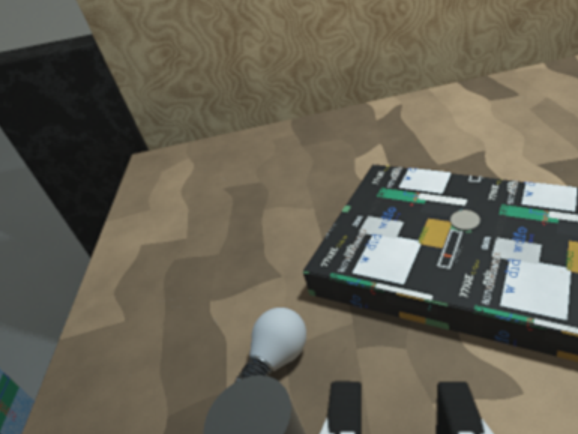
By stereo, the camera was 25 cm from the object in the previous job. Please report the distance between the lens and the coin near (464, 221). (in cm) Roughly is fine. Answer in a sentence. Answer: The coin near (464, 221) sits about 33 cm away.
